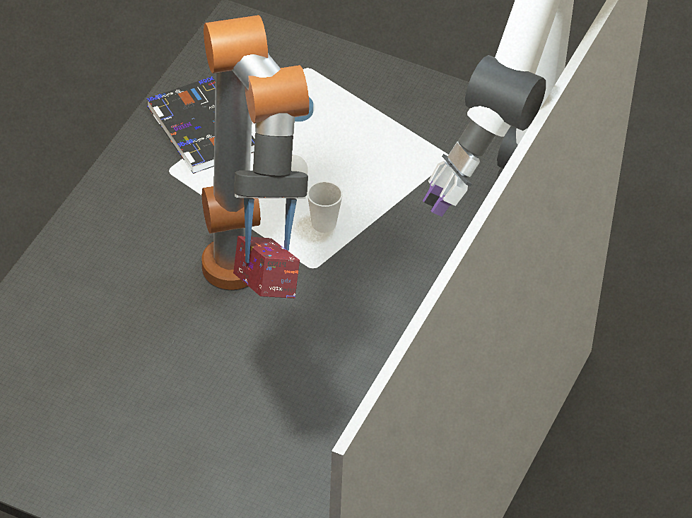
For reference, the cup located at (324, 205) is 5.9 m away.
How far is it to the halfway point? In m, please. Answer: 2.95 m
